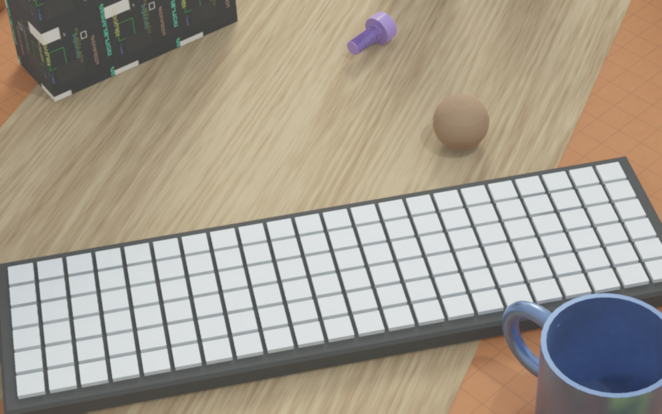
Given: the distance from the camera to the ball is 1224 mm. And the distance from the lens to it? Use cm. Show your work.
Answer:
Distance ≈ 122.4 cm (given)
There's nothing to calculate: the depth is 122.4 cm.
